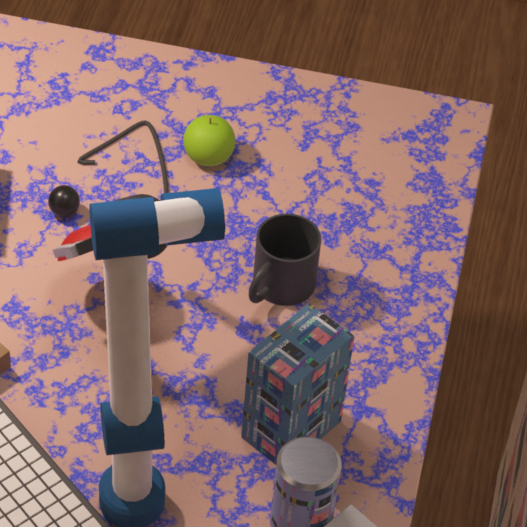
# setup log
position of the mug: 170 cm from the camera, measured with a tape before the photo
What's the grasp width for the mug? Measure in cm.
6

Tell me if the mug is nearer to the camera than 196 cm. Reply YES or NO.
YES

